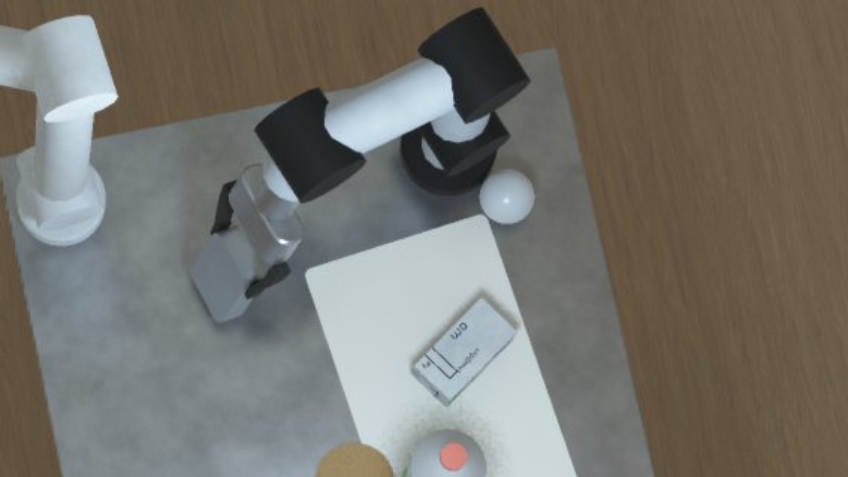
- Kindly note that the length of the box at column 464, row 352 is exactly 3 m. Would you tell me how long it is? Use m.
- 3 m can't be right. It looks like about 0.13 m.
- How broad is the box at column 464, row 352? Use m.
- Just about 0.06 m.
